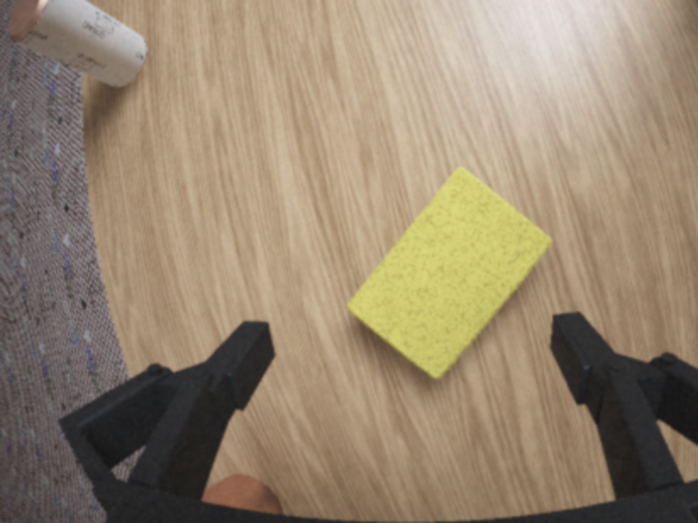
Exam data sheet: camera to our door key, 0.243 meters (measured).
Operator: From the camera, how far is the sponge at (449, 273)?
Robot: Depth: 0.252 meters.
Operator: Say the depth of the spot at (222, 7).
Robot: Close to 0.321 meters.
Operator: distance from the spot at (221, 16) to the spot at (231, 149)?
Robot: It's about 0.123 meters.
